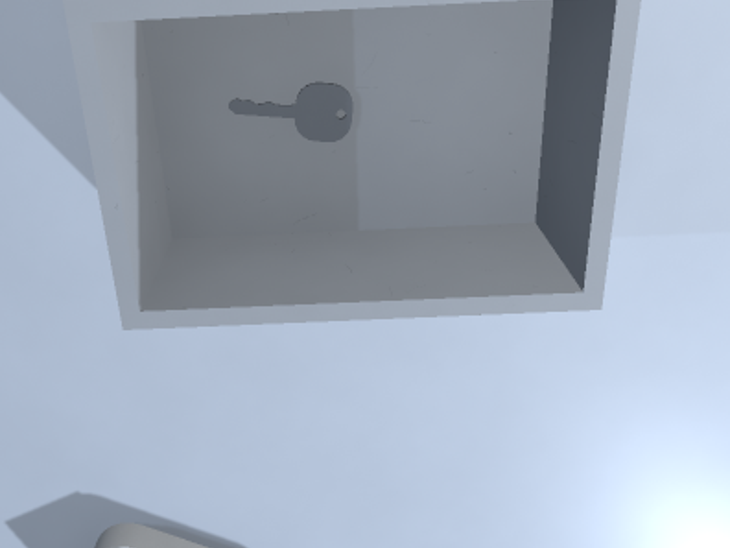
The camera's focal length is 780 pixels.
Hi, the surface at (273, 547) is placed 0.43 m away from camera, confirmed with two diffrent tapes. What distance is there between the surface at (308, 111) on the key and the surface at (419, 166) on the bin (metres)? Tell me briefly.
0.053 m
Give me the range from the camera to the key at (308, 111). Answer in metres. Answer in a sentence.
That's 0.324 m.
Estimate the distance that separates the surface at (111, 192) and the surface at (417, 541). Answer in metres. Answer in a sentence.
I get 0.27 m.
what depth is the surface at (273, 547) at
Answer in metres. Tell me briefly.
From what you told me, 0.43 m.
